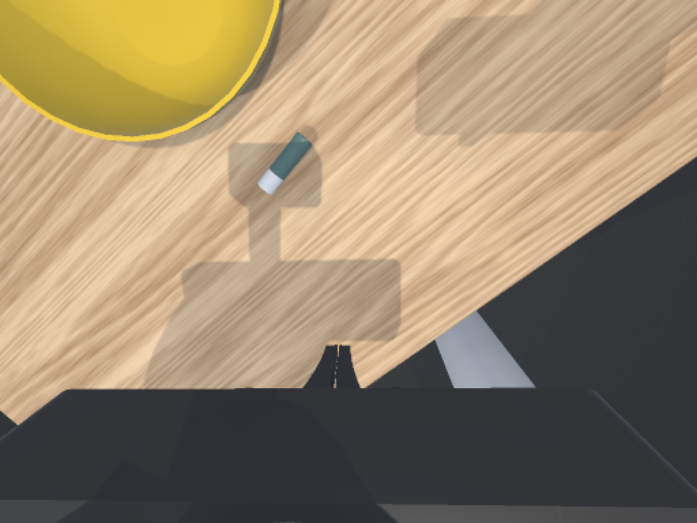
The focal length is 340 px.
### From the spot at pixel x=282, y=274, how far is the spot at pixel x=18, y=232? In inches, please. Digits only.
9.2

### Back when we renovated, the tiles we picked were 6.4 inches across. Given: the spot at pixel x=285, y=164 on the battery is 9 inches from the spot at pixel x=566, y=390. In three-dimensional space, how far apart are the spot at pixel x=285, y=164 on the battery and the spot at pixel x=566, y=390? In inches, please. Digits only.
9

